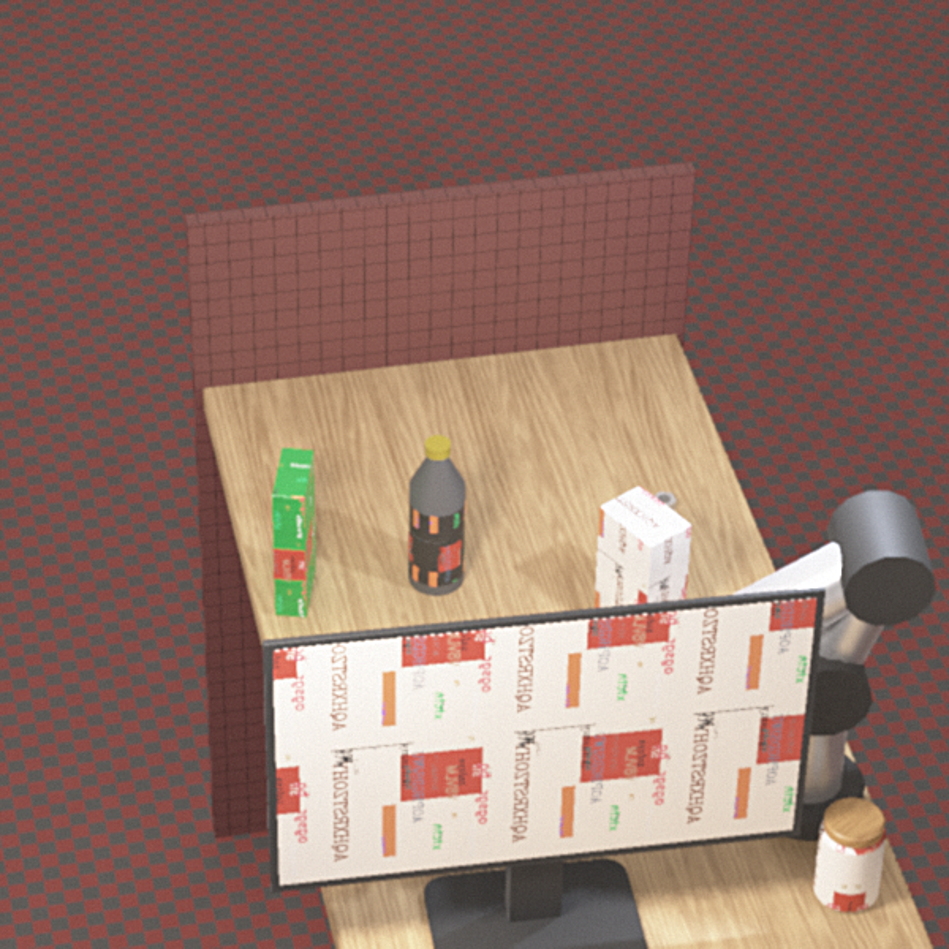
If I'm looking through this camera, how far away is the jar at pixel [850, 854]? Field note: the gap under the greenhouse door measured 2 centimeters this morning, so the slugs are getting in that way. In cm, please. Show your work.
Actual size ~ 12.0 cm
Edges: (843, 910), (856, 800)
Size in pixels = sqrt((856 - 843)**2 + (910 - 800)**2) = 111 px
Focal length ~ 3480 px
Depth = focal length * actual size / size in pixels = 3480 * 12.0 / 111 = 376.2 cm
